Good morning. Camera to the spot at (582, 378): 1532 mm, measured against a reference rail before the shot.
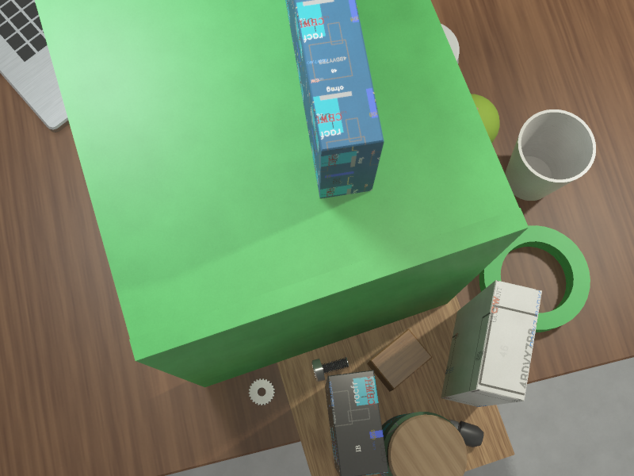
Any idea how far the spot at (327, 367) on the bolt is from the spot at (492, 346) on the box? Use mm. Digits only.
206
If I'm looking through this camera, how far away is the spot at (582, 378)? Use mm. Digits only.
1532
